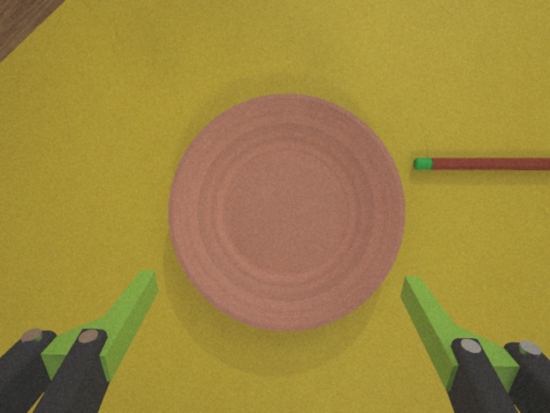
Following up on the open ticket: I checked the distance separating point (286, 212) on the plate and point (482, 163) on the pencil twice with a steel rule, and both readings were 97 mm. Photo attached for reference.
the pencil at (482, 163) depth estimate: 159 mm
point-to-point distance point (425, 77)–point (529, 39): 52 mm
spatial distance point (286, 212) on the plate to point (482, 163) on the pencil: 97 mm
